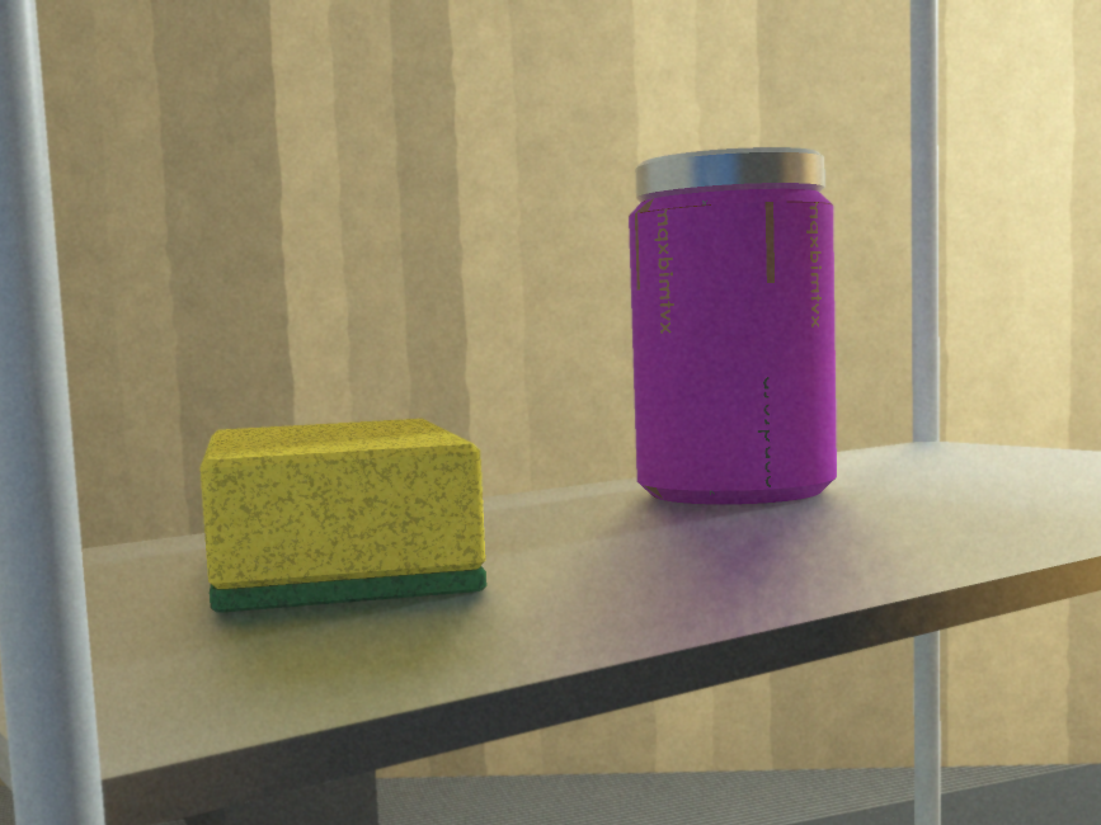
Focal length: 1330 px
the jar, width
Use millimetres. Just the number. 76
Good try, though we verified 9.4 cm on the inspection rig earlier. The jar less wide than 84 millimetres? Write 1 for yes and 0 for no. 0
